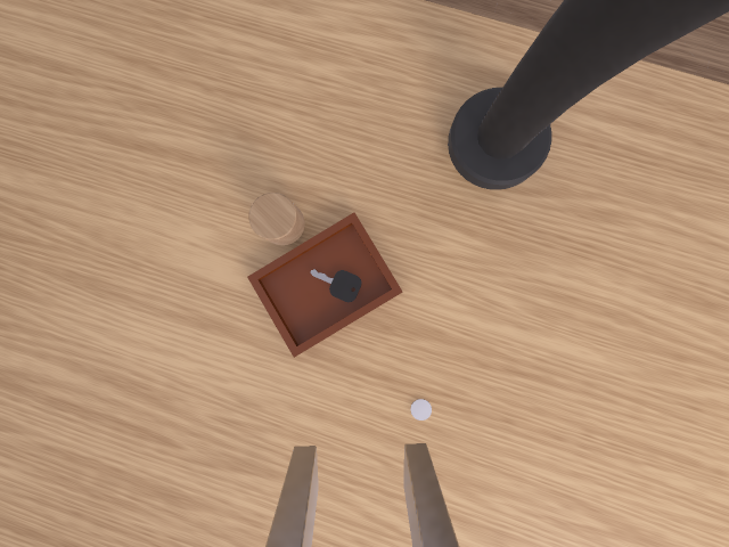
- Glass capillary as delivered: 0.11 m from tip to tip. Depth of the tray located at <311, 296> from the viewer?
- 0.383 m.
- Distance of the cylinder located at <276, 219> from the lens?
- 0.35 m.
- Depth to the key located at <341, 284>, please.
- 0.379 m.
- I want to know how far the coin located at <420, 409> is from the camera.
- 0.375 m.
